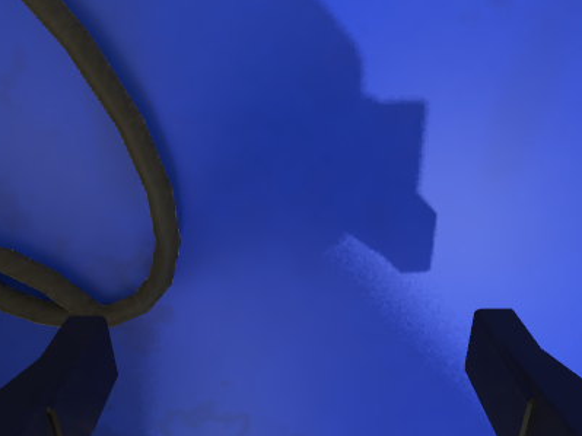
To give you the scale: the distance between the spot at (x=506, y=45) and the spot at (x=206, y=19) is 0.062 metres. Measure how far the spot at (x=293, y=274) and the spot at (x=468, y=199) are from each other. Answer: 0.046 metres
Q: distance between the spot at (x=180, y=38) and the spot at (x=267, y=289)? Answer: 0.062 metres
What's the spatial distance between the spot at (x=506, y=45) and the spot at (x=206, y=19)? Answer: 0.062 metres
